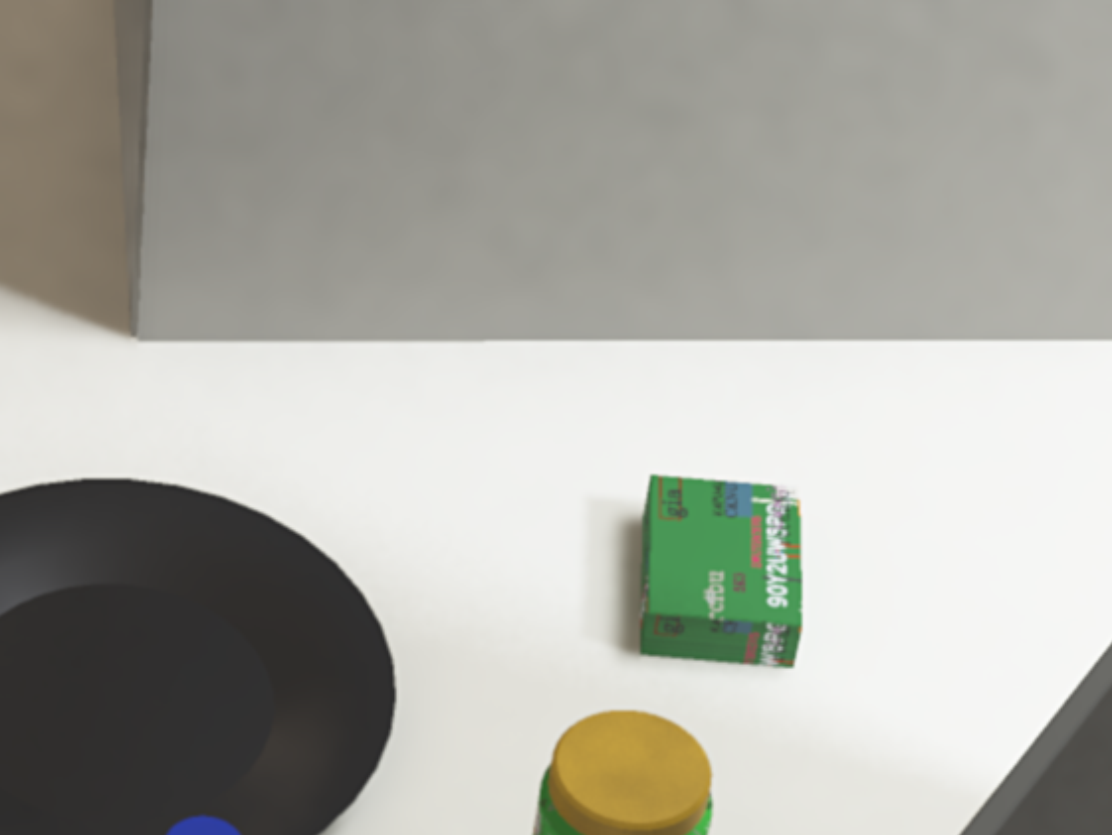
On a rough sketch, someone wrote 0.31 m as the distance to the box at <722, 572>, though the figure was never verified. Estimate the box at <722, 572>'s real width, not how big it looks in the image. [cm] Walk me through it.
Depth ≈ 190.6 cm
Edge pixels: (642, 564), (800, 577)
Size in the image = √((800 − 642)² + (577 − 564)²) = 159 px
Focal length ≈ 4310 px
Actual size = depth × size in the image / focal length = 190.6 × 159 / 4310 = 7.0 cm
